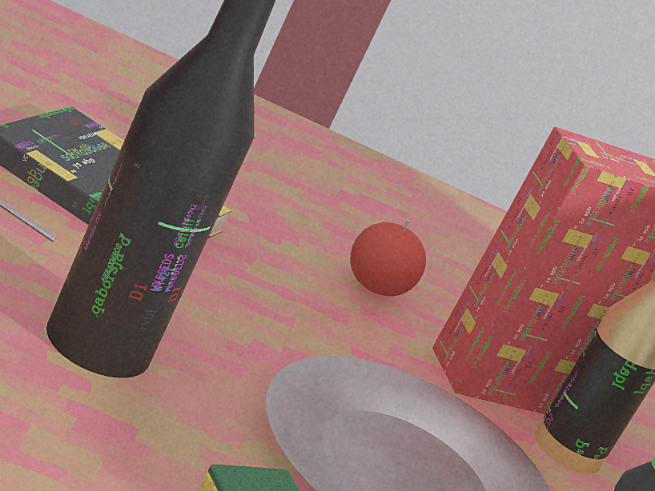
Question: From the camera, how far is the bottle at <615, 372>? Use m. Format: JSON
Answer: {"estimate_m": 1.165}

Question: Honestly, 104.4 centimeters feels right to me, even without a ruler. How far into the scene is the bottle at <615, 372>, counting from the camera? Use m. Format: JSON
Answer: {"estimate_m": 1.165}

